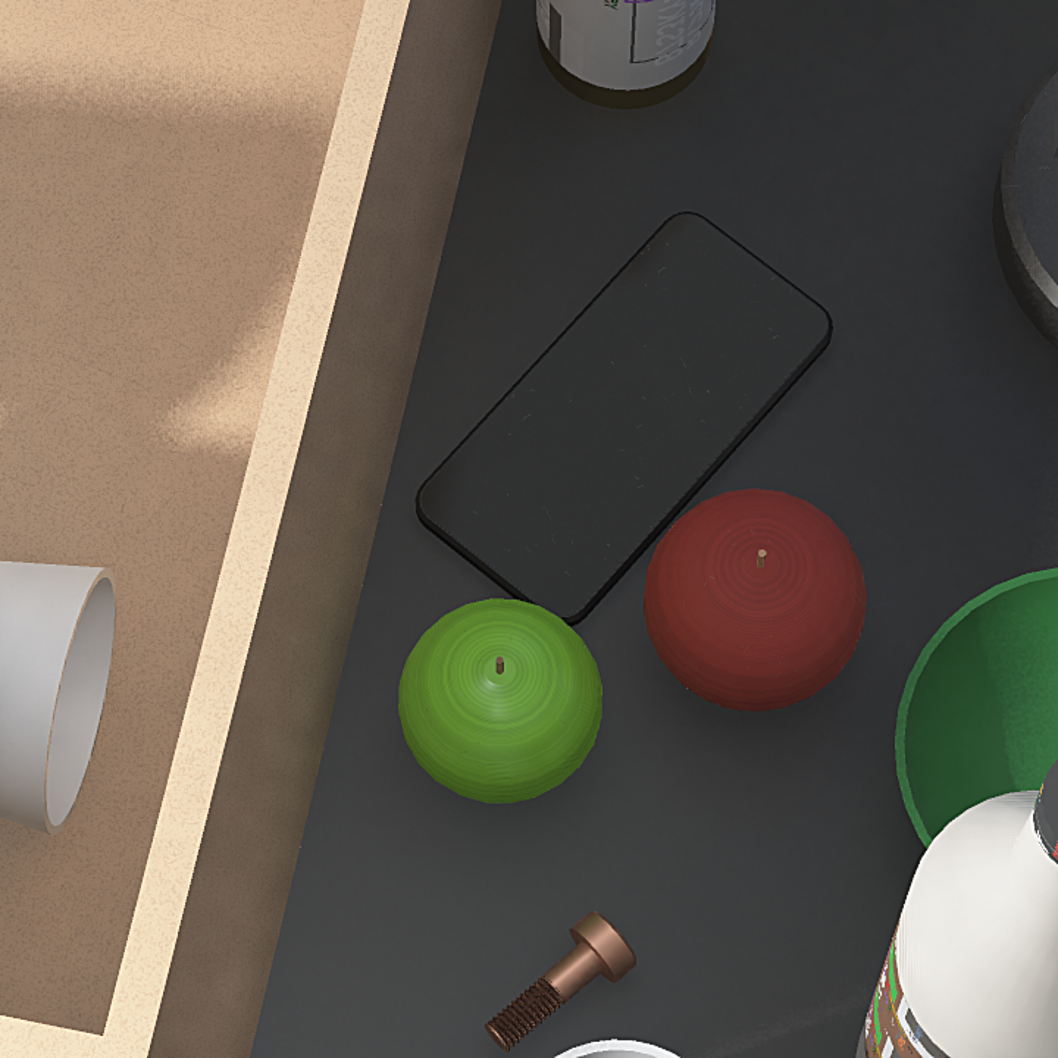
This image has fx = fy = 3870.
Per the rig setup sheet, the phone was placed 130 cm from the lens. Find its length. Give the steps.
Distance ≈ 130.0 cm (given)
Opposite edges: (483, 573), (762, 262)
Span in pixels = √((762 - 483)² + (573 - 262)²) = 418 px
True span = distance · span in pixels / focal length = 130.0 · 418 / 3870 = 14.0 cm
